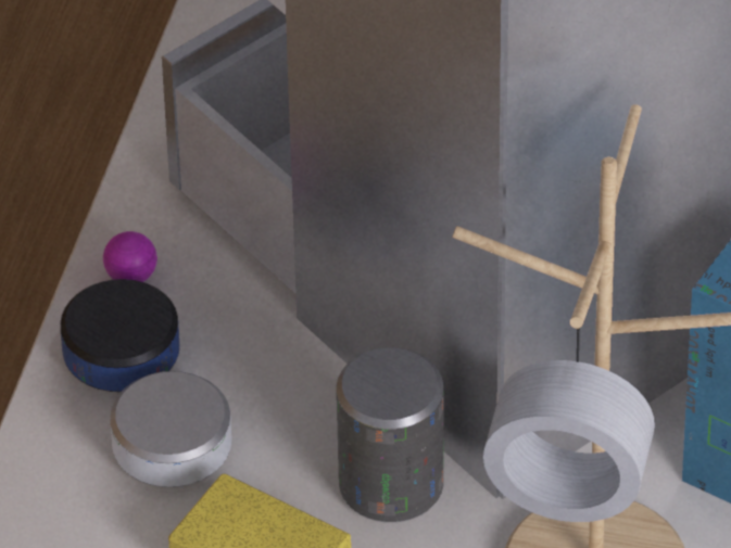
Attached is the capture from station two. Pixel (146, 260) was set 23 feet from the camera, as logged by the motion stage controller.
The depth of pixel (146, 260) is 23 feet.
